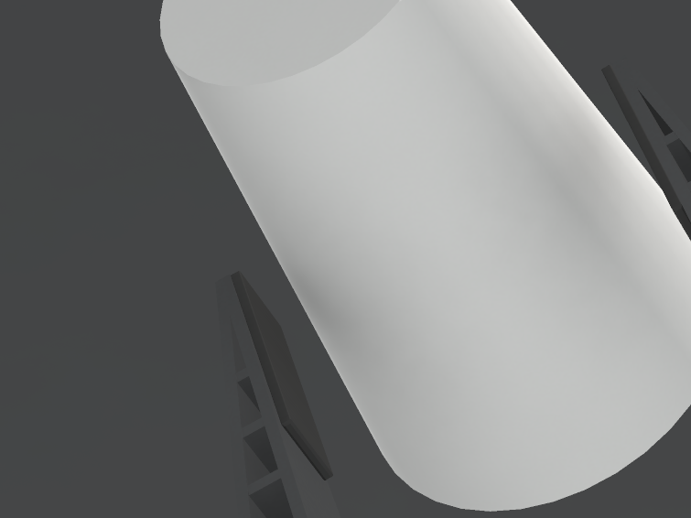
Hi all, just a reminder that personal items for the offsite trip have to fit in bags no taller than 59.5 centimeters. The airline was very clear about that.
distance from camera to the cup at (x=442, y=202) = 60.1 centimeters
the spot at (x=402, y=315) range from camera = 61.8 centimeters
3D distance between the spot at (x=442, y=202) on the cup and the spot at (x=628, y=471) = 142.6 centimeters
